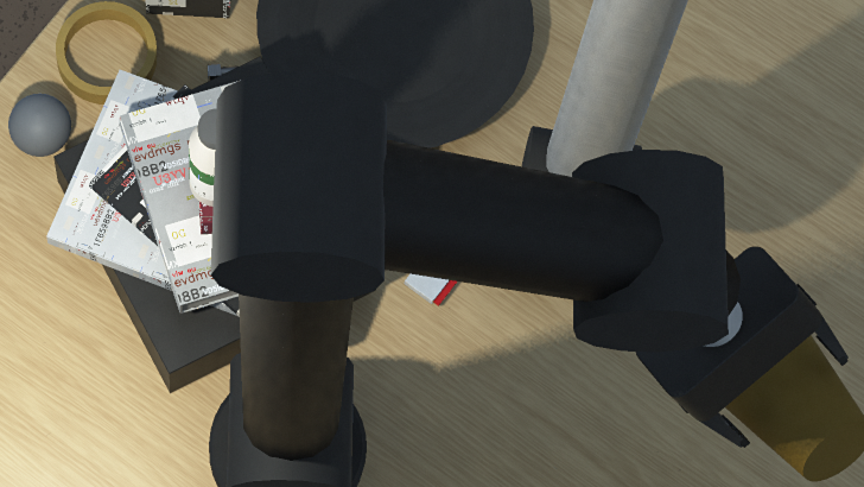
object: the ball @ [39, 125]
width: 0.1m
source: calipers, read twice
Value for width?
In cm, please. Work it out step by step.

True size ≈ 10.0 cm (from the question)
Answer: 10.0 cm
